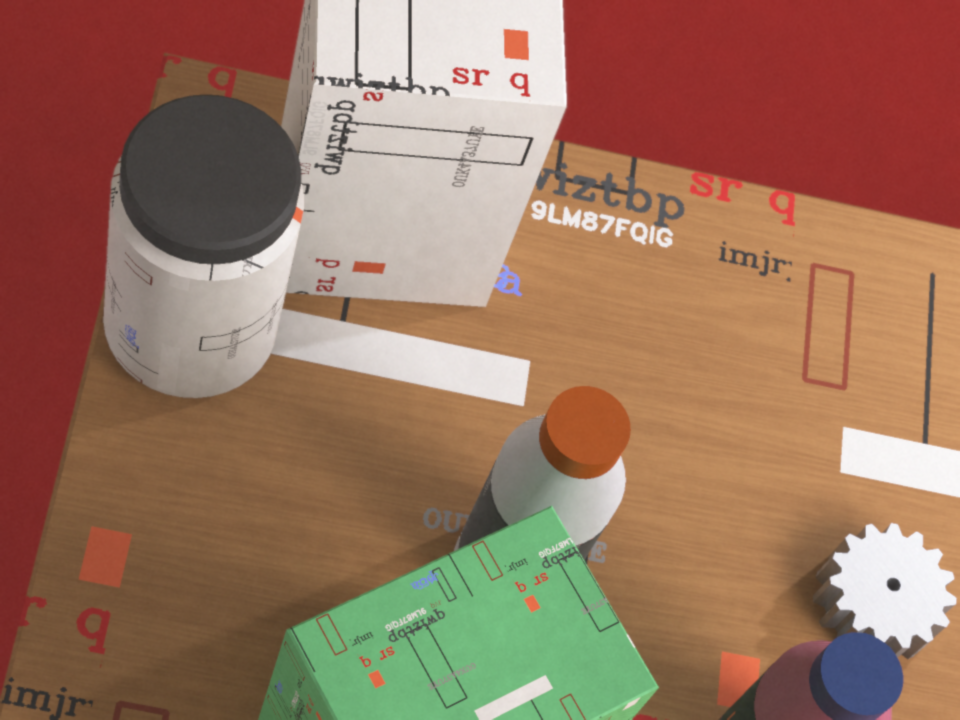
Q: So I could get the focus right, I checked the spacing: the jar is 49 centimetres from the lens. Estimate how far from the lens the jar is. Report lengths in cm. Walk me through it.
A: Depth ≈ 49.0 cm (as stated)
No estimate is needed, so the answer is 49.0 cm.
